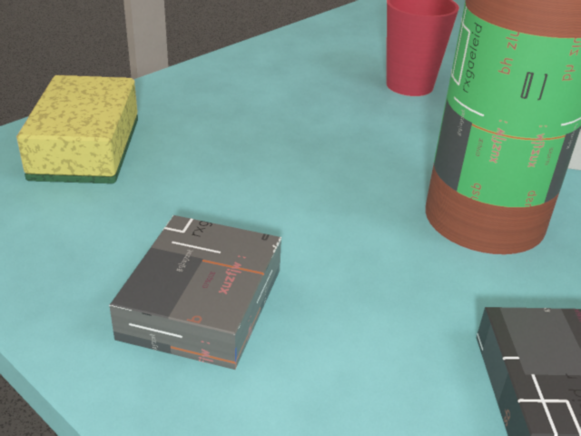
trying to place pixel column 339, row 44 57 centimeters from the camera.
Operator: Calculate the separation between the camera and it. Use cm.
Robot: 76.6 cm
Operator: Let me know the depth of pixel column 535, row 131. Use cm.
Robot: 42 cm
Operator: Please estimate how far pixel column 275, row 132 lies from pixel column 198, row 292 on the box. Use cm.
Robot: 24.3 cm
